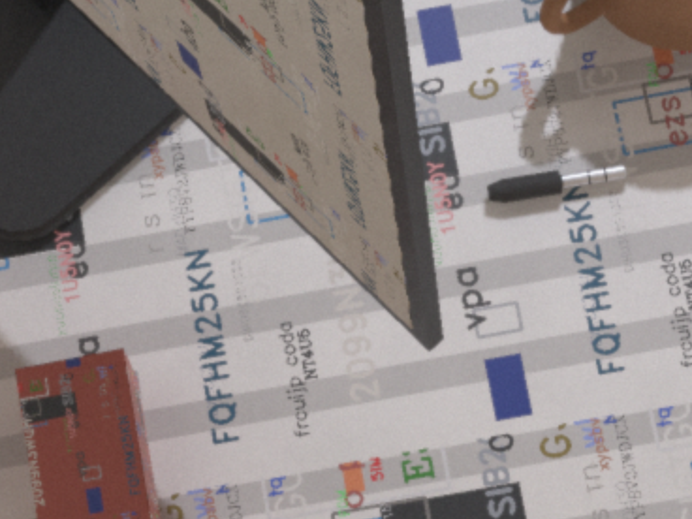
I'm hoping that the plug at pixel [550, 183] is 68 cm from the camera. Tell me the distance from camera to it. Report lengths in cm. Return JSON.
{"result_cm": 127.9}
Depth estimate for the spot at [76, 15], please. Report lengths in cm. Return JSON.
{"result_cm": 132.5}
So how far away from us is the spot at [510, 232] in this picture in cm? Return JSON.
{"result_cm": 128.4}
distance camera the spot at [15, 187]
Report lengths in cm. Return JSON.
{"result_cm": 129.8}
